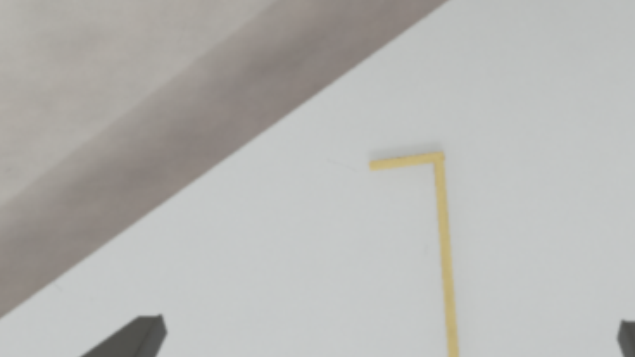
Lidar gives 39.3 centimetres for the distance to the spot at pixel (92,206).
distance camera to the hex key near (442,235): 20 centimetres
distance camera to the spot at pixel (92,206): 39.3 centimetres
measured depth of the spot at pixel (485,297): 19.3 centimetres
